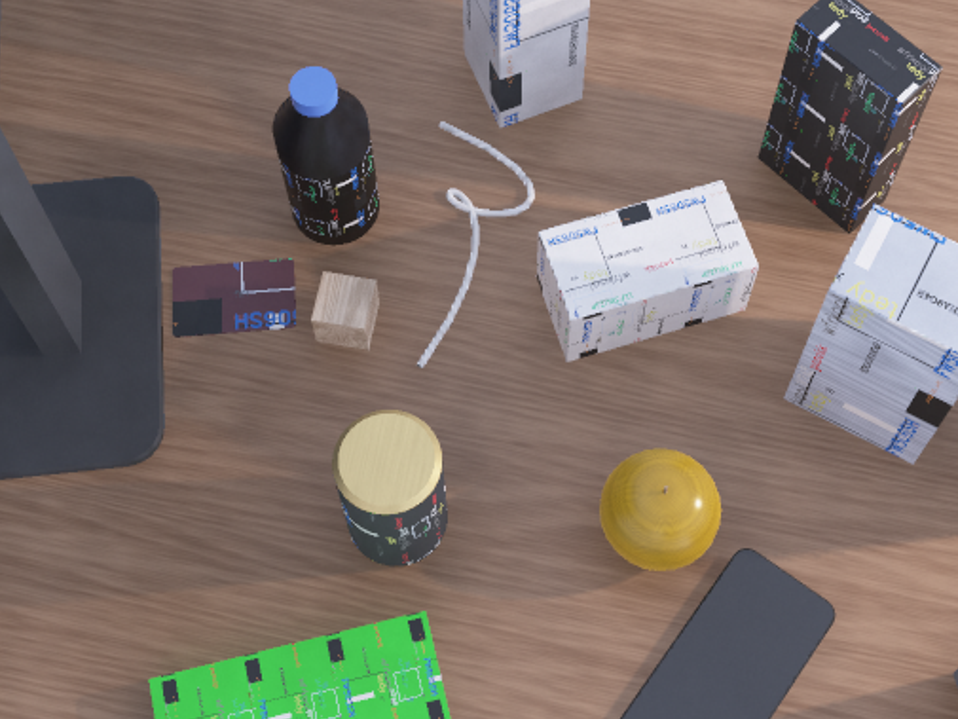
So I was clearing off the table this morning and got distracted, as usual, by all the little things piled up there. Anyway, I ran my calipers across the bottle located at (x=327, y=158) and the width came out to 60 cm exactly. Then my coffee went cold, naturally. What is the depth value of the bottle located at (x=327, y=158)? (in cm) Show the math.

60 cm can't be right, so I'll go by the picture.
Physical size ~ 6.0 cm
Edges: (281, 162), (371, 147)
Size in pixels = sqrt((371 - 281)**2 + (162 - 147)**2) = 91 px
Focal length ~ 1690 px
Depth = focal length * physical size / size in pixels = 1690 * 6.0 / 91 = 111.4 cm
